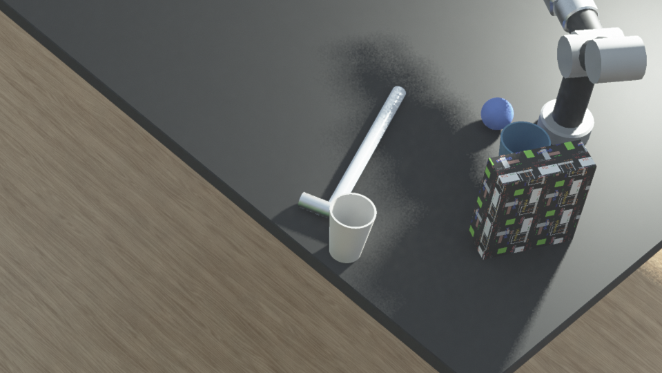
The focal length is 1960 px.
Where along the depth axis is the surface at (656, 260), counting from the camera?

14.7 ft

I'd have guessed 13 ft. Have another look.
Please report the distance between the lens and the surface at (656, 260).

14.7 ft

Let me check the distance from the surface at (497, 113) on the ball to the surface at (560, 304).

1.3 ft

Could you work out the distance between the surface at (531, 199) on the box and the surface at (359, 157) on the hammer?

1.1 ft

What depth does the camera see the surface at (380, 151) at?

11.1 ft

